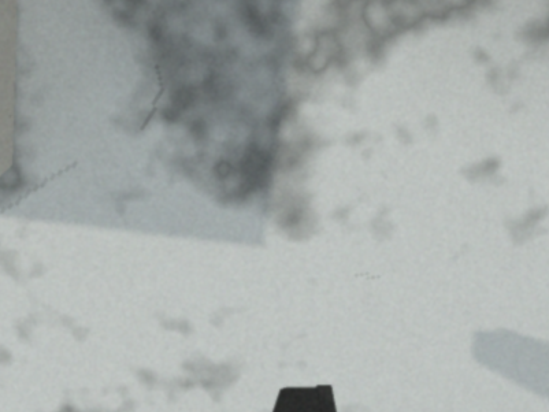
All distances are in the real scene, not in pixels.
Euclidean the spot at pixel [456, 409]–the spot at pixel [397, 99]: 7 centimeters.
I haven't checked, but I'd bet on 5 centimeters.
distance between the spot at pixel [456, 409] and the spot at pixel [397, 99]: 7 centimeters.
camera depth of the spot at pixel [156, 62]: 12 centimeters.
